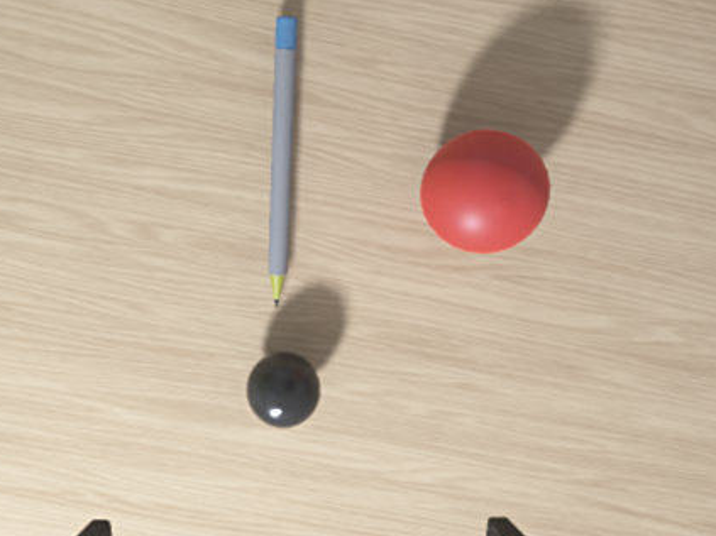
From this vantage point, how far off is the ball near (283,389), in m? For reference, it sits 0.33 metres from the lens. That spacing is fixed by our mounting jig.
0.33 metres
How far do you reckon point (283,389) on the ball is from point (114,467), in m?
0.153 metres
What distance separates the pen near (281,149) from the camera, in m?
0.318 metres
